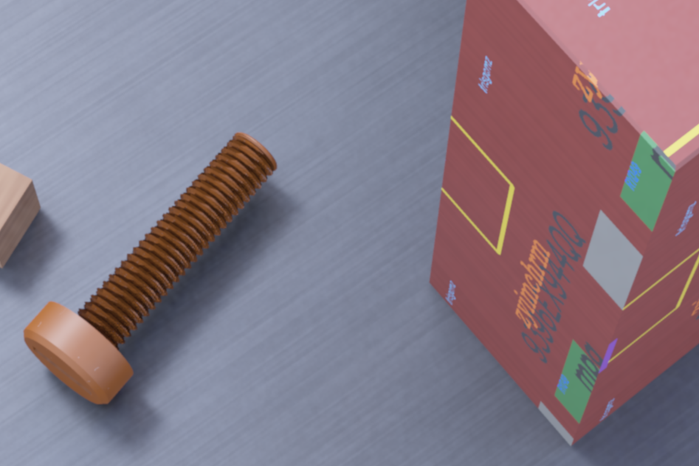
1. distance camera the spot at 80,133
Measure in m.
0.663 m
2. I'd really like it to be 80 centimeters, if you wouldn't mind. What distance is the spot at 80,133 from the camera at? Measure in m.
0.663 m
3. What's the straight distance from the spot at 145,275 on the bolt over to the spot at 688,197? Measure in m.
0.198 m
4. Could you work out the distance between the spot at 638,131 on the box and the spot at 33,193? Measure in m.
0.243 m
